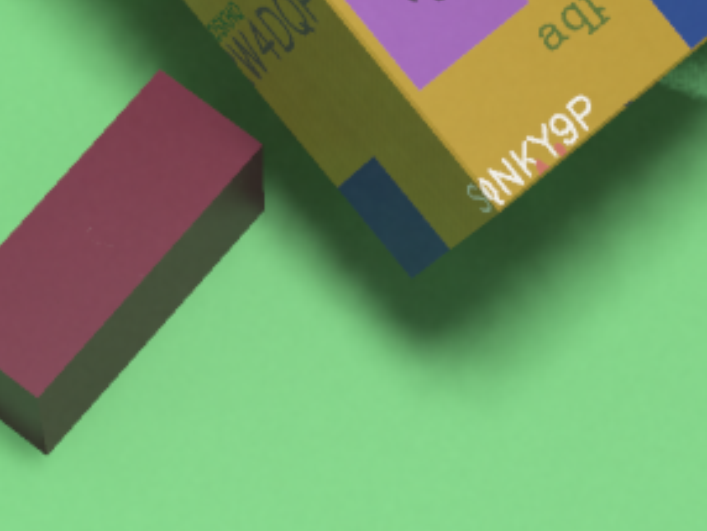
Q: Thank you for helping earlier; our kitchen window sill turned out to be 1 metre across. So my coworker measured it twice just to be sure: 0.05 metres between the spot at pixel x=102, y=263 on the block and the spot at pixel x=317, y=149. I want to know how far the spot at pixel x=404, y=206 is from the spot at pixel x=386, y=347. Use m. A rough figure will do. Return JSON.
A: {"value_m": 0.06}
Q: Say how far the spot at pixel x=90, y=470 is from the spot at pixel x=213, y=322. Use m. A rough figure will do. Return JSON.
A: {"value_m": 0.04}
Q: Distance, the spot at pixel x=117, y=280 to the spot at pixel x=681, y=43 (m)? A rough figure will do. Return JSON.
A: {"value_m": 0.12}
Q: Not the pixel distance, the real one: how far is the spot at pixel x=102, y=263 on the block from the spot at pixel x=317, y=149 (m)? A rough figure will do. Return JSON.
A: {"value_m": 0.05}
